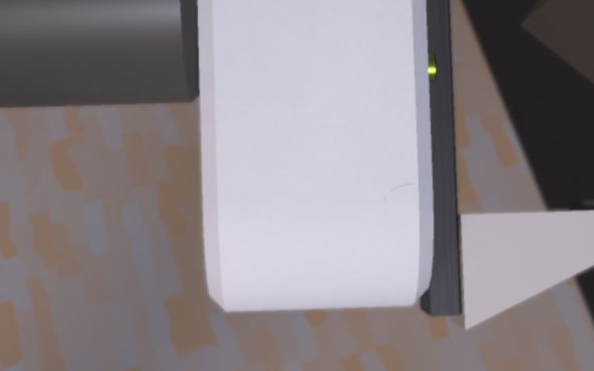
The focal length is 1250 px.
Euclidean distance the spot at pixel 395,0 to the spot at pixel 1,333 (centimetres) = 42
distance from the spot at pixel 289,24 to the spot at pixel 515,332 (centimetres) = 40
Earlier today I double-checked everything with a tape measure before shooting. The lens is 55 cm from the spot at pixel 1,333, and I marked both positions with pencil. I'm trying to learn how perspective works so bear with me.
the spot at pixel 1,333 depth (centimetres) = 55
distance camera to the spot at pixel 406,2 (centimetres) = 19
